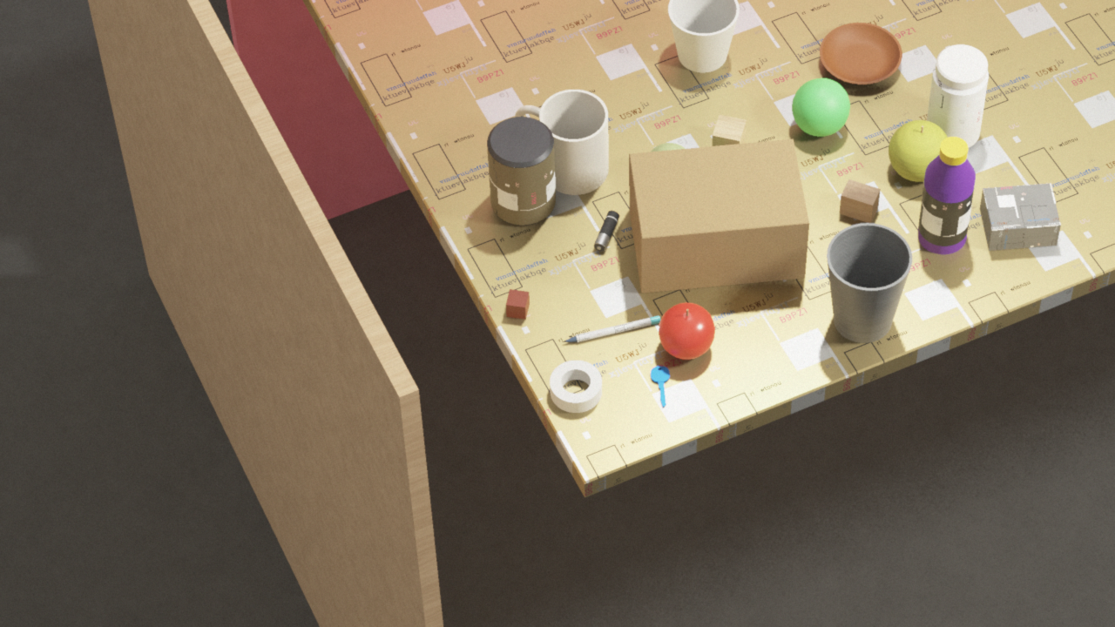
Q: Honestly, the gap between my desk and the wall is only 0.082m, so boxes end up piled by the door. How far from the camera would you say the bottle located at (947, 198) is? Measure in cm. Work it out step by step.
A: Real size ≈ 5.5 cm
Opposite edges: (922, 191), (972, 199)
Size in the image = √((972 - 922)² + (199 - 191)²) = 51 px
Focal length ≈ 2860 px
Distance from the camera = focal length · real size / size in the image = 2860 · 5.5 / 51 = 308.4 cm
